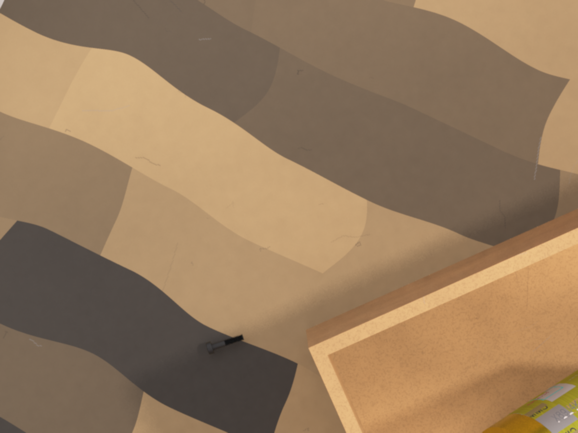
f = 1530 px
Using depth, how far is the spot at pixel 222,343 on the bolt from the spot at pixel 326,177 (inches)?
4.6 inches
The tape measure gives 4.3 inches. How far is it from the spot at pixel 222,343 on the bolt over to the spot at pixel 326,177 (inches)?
4.3 inches
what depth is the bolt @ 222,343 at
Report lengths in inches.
33.5 inches
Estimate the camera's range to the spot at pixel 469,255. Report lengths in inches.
33.7 inches
